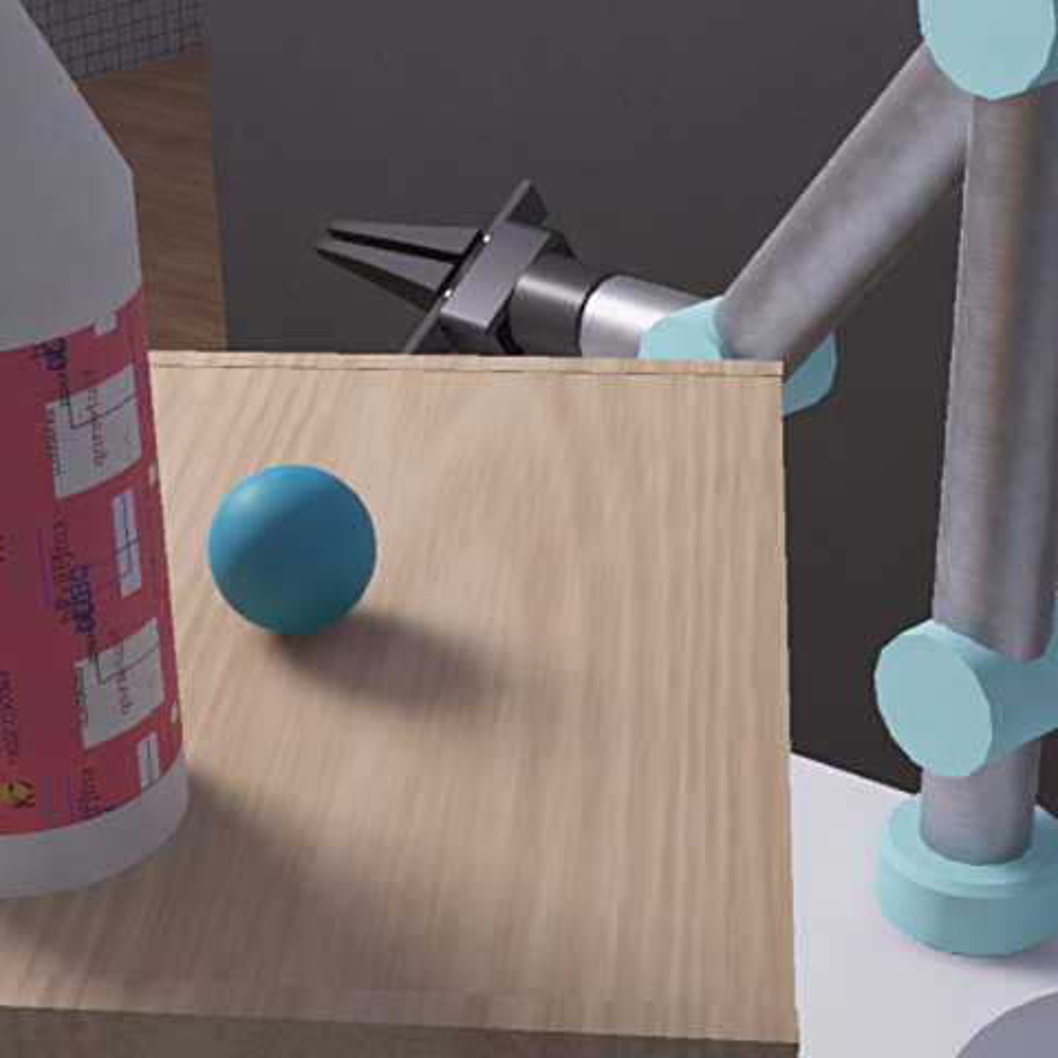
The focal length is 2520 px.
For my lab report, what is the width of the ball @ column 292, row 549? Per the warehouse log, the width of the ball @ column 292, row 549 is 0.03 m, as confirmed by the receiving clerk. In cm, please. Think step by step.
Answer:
Physical span = 3.0 cm, as given
There's nothing to calculate: the width is 3.0 cm.
